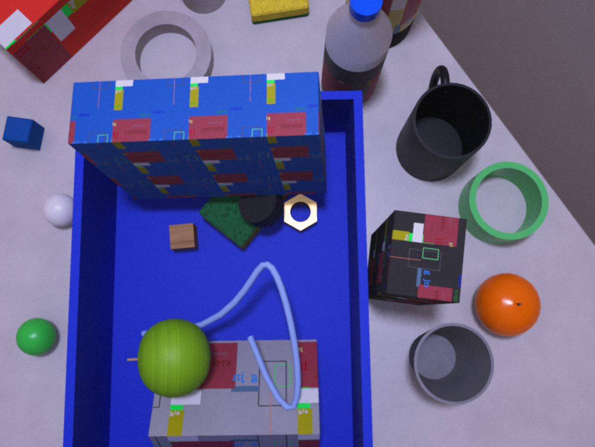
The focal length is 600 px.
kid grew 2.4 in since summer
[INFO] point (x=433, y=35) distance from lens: 30 in
